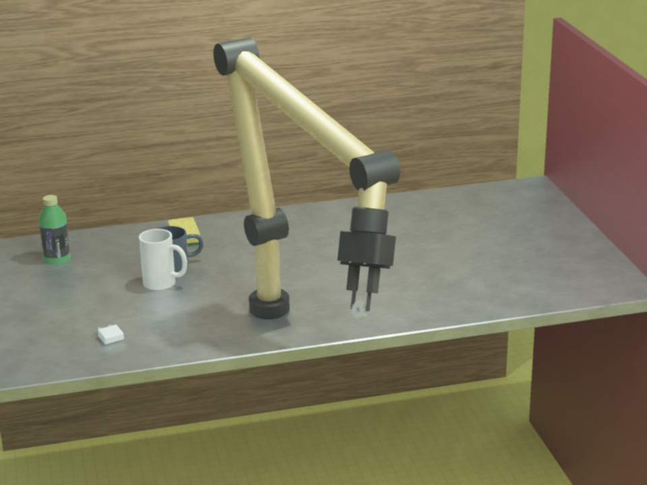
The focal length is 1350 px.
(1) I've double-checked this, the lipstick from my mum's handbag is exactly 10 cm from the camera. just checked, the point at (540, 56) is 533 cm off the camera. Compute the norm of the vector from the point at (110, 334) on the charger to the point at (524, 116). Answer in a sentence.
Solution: I get 283 cm.
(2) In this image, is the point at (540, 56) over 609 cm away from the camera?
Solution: no
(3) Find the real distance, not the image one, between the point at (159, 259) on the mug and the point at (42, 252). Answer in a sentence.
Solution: It comes to 26 cm.
